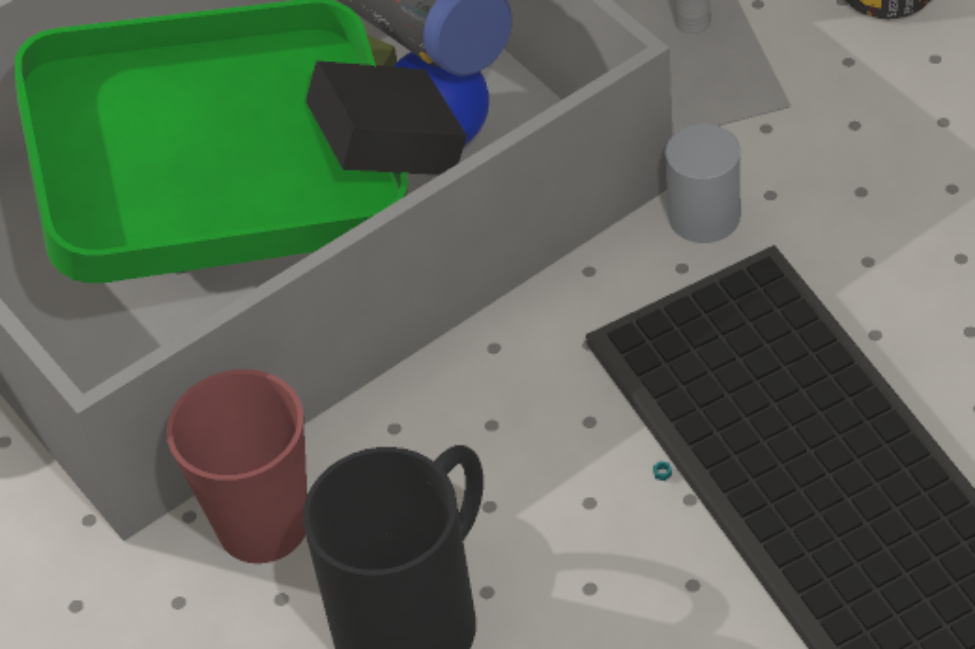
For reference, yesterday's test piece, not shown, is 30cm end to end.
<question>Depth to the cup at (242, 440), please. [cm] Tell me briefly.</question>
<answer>About 134cm.</answer>
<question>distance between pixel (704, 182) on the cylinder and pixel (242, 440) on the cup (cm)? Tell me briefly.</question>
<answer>Somewhere around 31cm.</answer>
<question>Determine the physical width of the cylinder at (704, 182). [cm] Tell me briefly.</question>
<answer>Somewhere near 4cm.</answer>
